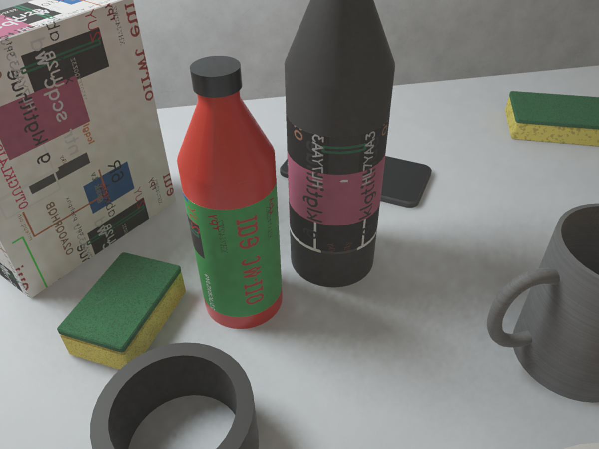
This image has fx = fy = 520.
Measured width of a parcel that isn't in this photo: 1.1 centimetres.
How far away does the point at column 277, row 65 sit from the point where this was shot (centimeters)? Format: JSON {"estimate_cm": 99.3}
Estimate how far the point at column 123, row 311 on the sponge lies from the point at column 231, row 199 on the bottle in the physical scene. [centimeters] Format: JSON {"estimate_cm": 13.5}
